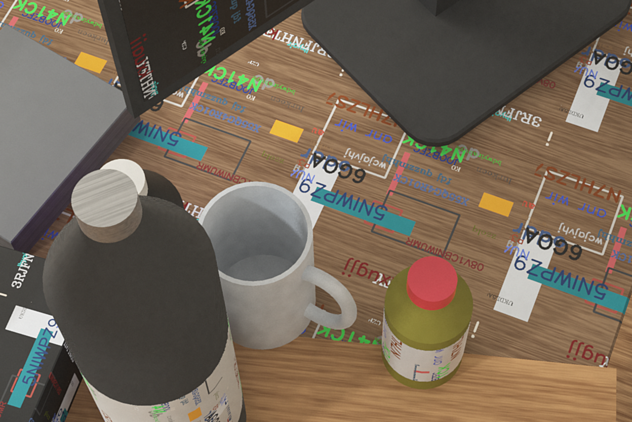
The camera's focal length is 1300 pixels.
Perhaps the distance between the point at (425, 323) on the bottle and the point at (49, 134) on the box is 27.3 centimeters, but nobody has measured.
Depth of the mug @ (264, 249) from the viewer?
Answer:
90.5 centimeters
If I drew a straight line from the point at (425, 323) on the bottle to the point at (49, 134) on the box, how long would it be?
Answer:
32 centimeters
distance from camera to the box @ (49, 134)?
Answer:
93.1 centimeters
